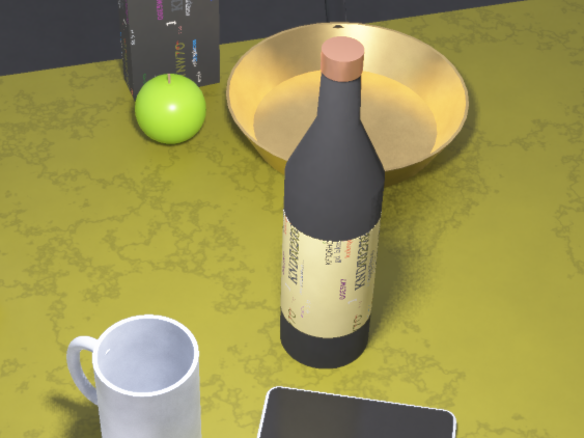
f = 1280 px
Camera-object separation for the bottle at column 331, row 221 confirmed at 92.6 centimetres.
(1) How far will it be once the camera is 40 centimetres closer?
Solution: It works out to 52.6 centimetres.
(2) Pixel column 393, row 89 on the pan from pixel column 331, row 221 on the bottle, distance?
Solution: It comes to 40.6 centimetres.
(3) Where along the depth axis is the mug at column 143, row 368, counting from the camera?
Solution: The depth is 97.4 centimetres.
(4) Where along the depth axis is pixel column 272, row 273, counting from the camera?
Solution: 111.7 centimetres from the camera.
